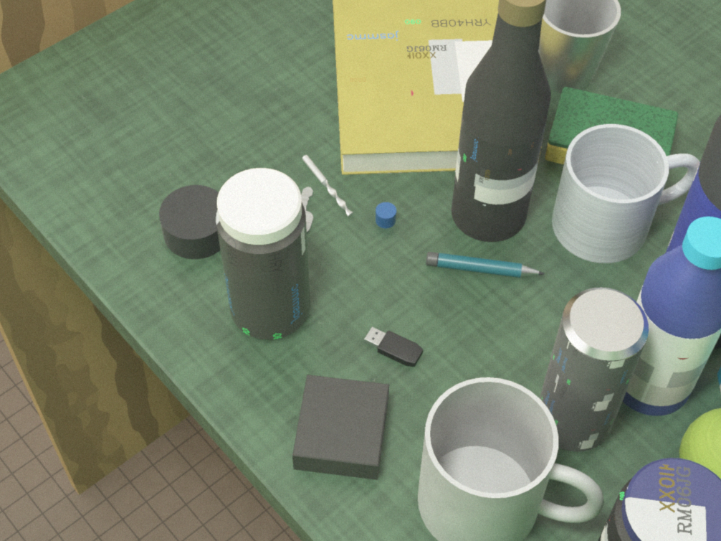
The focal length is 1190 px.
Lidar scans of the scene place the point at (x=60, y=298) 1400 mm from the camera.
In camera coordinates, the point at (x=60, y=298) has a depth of 1400 mm.
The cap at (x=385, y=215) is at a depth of 922 mm.
